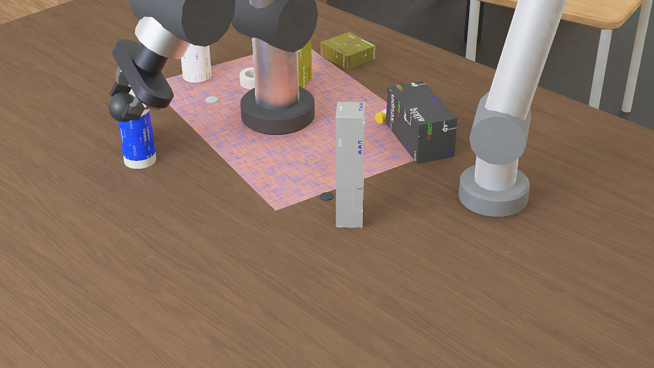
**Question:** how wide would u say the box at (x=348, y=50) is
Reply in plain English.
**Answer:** Around 0.09 m, I'd say.

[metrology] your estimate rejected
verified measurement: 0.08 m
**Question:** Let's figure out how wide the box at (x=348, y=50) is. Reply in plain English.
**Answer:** Using the given value, 0.08 m.

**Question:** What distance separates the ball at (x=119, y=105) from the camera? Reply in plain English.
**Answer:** The camera is 1.19 m from the ball at (x=119, y=105).

